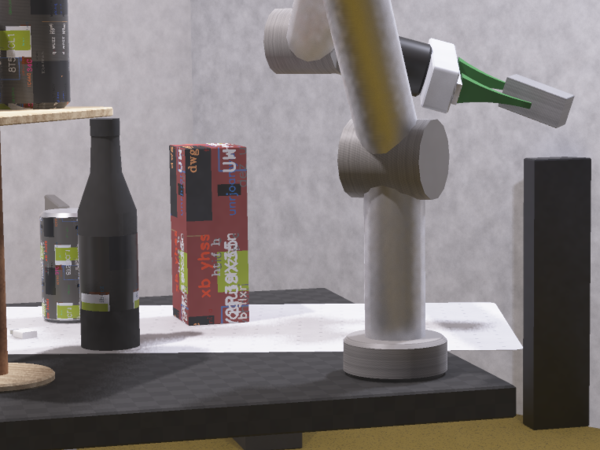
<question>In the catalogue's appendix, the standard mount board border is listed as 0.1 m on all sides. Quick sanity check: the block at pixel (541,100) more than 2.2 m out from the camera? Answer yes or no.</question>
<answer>No.</answer>
